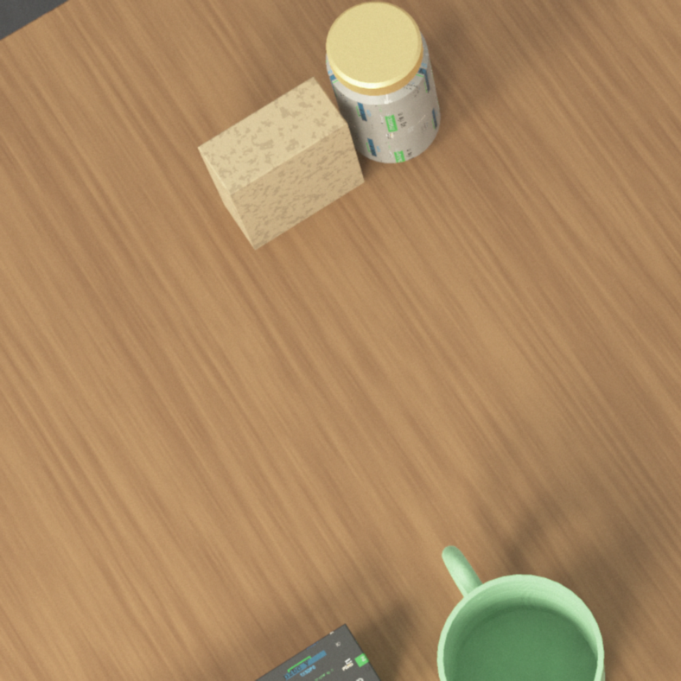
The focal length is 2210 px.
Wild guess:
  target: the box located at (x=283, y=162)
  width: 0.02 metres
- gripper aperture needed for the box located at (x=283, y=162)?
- 0.08 metres
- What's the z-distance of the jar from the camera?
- 1.27 metres
